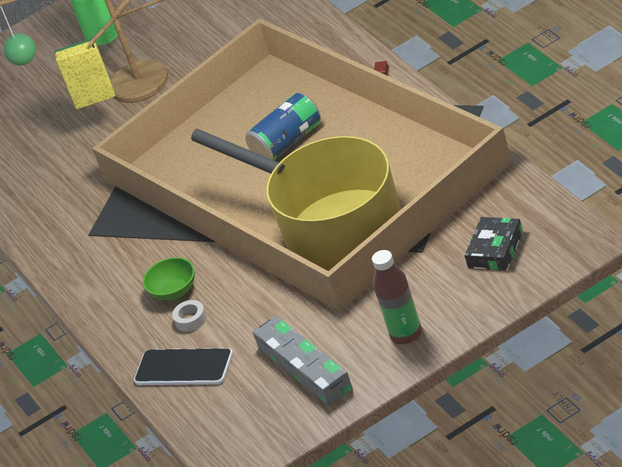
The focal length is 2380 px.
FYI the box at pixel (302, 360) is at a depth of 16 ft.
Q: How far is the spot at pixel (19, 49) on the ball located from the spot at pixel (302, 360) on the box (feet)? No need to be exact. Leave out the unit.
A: 4
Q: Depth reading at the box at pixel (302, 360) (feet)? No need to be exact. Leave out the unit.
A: 16
